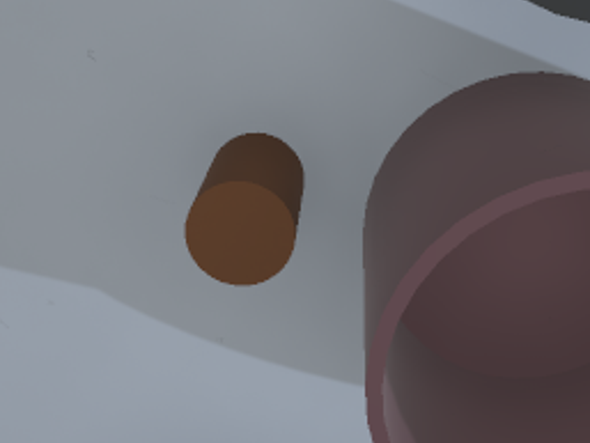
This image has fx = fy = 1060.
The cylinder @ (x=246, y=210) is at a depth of 215 millimetres.
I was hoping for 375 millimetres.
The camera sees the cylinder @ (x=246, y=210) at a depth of 215 millimetres.
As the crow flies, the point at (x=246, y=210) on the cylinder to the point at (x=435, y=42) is 62 millimetres.
